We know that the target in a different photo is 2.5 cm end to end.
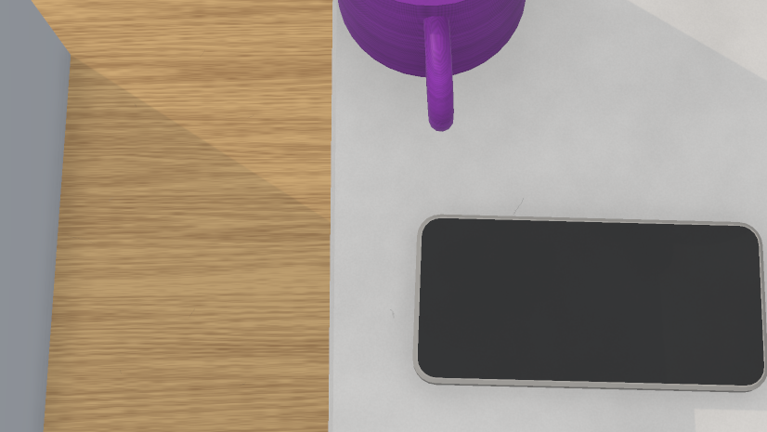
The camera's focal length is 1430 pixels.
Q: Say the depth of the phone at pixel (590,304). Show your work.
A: Real span ≈ 14.1 cm
Endpoints: (415, 298), (766, 307)
Span in pixels = √((766 - 415)² + (307 - 298)²) = 351 px
Depth = focal length · real span / span in pixels = 1430 · 14.1 / 351 = 57.4 cm
